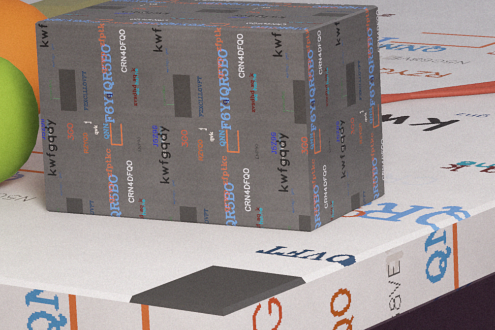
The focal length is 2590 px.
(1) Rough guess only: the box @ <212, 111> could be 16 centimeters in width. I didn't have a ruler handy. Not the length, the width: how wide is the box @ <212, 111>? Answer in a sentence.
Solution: The span of the box @ <212, 111> from edge to edge is 13.6 centimeters.
